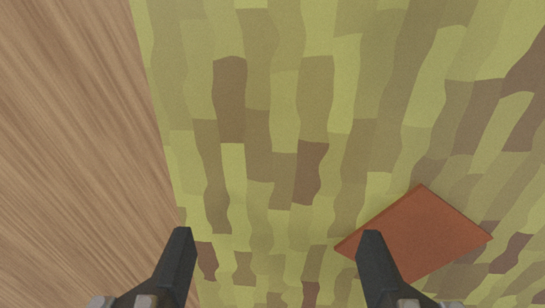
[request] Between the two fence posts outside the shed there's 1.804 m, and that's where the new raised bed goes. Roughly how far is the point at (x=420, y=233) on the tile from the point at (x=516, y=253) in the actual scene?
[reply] 0.07 m.
